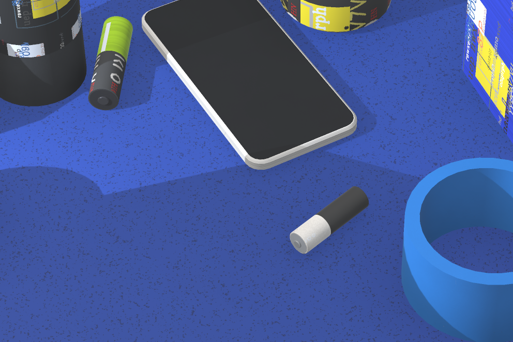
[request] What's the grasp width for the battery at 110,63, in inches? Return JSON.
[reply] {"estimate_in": 0.7}
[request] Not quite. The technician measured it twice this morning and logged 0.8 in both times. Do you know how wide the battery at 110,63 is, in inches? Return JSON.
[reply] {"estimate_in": 0.8}
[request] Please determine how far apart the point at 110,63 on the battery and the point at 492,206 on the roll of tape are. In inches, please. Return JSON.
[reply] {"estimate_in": 11.4}
